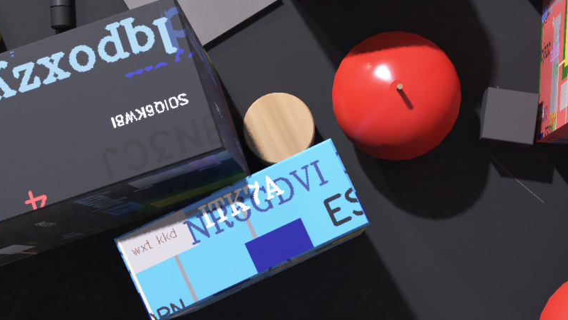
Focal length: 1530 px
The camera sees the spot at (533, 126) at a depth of 29 inches.
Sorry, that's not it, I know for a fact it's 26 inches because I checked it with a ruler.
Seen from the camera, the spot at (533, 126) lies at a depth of 26 inches.
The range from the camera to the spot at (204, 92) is 20 inches.
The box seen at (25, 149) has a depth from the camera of 20 inches.
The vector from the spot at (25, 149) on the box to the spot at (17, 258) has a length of 7 inches.
